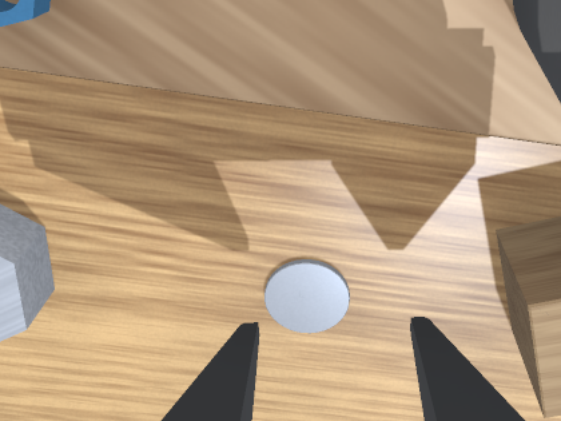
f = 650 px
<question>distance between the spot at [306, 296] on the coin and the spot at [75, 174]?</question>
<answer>Roughly 63 millimeters.</answer>
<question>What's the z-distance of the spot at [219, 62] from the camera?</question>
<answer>Roughly 142 millimeters.</answer>
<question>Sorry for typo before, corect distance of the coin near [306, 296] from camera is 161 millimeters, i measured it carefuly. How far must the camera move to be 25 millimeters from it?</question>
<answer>136 millimeters.</answer>
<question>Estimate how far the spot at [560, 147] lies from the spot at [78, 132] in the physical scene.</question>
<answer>Roughly 107 millimeters.</answer>
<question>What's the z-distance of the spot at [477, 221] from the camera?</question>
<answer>Roughly 149 millimeters.</answer>
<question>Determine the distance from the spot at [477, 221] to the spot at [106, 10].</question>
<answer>Roughly 94 millimeters.</answer>
